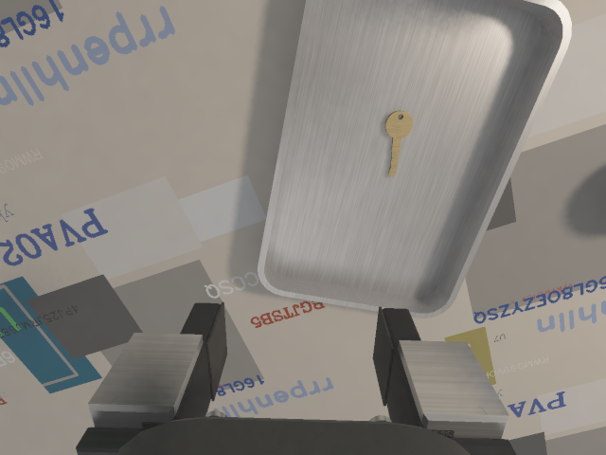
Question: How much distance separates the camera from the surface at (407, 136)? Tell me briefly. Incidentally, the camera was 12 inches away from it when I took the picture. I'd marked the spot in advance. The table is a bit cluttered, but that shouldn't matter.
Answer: It's 12 inches, as stated.

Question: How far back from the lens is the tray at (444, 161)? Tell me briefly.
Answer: That's 12.4 inches.

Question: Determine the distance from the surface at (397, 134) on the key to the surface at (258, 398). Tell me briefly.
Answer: Straight line: 12.6 inches.

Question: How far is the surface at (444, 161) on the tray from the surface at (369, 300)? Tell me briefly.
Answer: Straight line: 5.4 inches.

